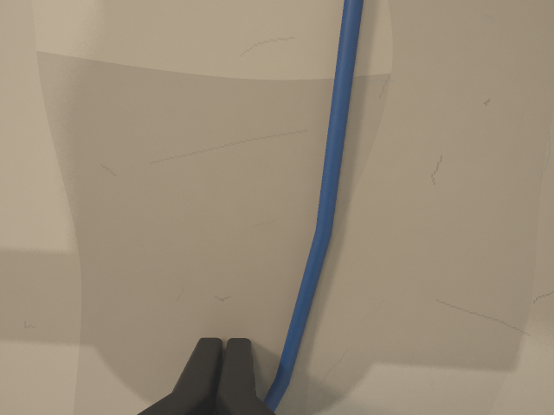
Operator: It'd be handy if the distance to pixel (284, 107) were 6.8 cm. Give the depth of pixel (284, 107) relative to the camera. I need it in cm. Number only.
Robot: 8.3
